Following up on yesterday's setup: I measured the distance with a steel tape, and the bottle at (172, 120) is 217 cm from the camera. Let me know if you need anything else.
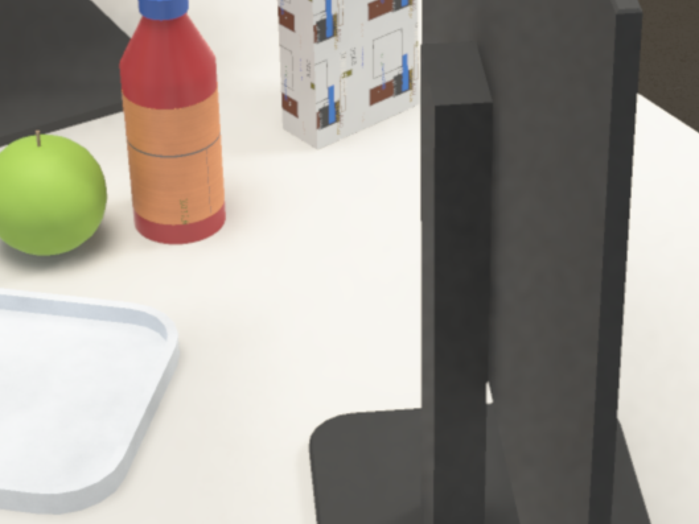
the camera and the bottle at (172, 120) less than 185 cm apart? No
